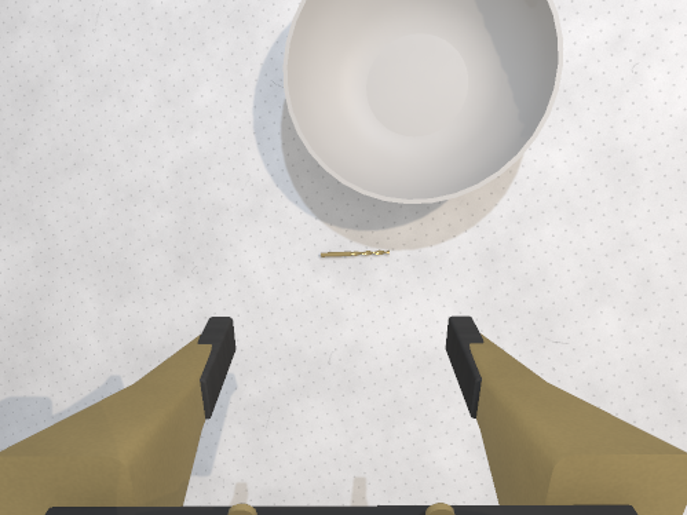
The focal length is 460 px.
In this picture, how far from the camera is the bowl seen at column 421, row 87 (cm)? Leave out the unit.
34.1
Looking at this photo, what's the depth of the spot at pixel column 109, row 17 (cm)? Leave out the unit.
38.2
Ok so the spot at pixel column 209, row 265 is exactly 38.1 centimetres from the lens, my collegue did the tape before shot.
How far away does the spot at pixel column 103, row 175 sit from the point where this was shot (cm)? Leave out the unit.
39.2
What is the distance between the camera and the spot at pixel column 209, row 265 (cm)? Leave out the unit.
38.1
